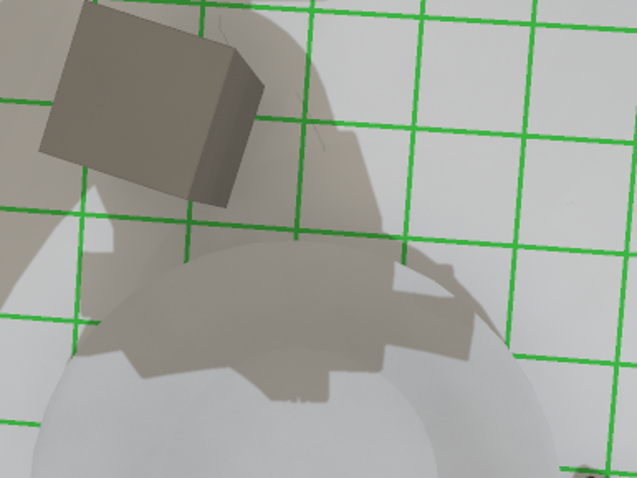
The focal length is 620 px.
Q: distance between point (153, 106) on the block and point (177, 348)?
Approx. 73 mm.
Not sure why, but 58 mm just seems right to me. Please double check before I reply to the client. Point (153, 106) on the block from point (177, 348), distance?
Approx. 73 mm.
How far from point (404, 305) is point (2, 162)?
Approx. 138 mm.
